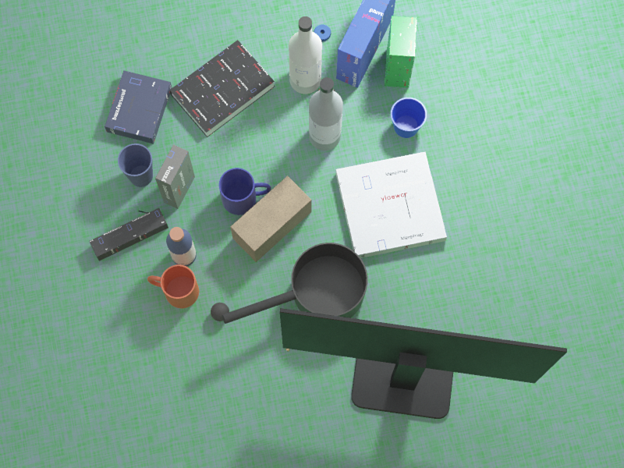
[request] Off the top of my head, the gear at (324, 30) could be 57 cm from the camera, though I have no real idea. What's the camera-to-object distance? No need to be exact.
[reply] 296 cm.
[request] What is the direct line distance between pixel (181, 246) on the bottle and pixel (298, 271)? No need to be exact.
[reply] 28 cm.
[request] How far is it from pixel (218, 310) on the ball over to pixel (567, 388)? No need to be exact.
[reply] 80 cm.
